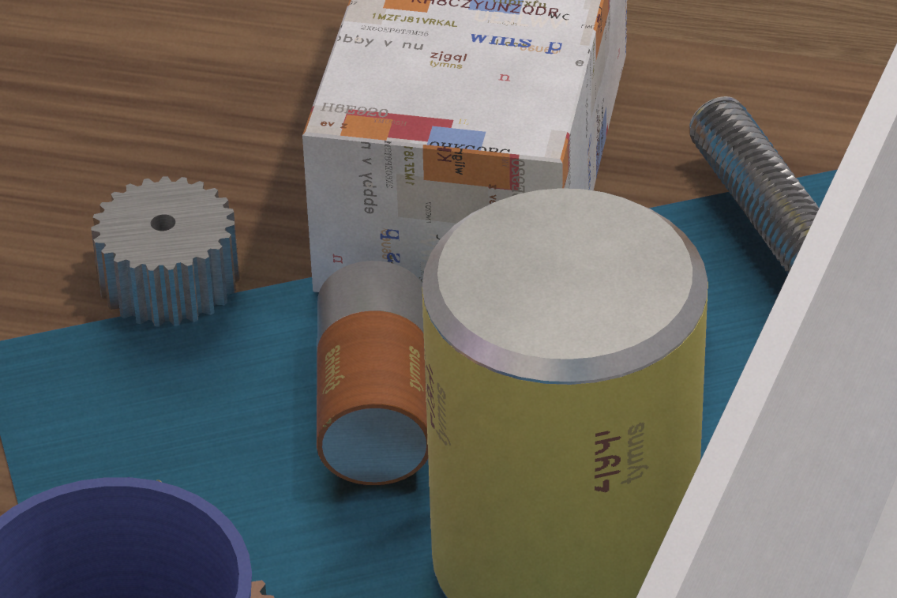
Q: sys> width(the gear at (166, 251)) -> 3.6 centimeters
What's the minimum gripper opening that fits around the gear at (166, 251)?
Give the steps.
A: Real size = 3.6 cm, as given
No estimate is needed, so the answer is 3.6 cm.
